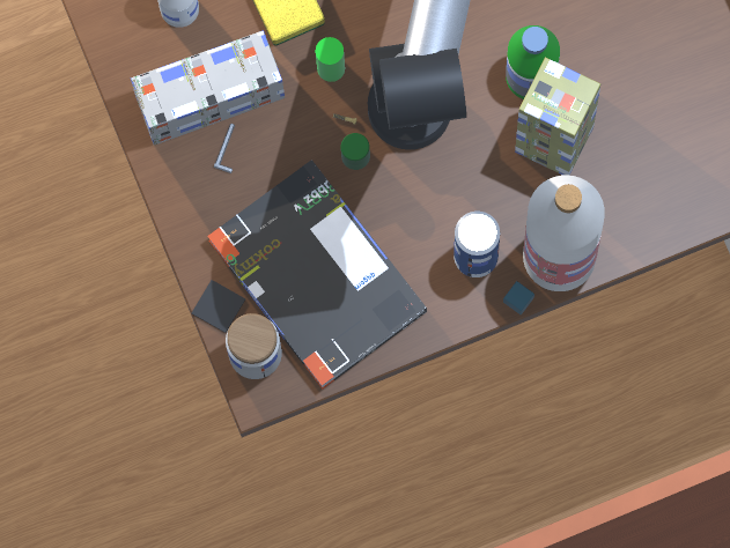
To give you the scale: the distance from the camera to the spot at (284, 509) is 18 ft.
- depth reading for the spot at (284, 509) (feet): 18
